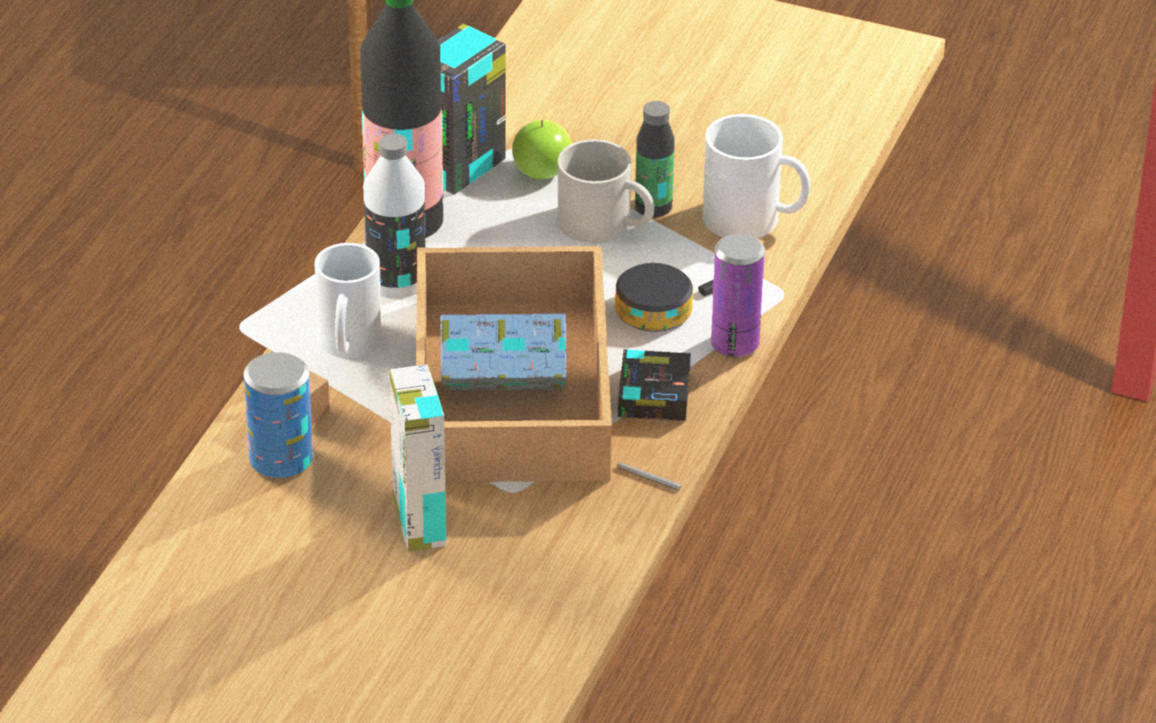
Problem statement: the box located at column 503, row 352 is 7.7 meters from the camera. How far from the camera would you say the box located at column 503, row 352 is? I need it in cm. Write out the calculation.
Distance from the camera = 770.0 cm, as given
There's nothing to calculate: the depth is 770.0 cm.
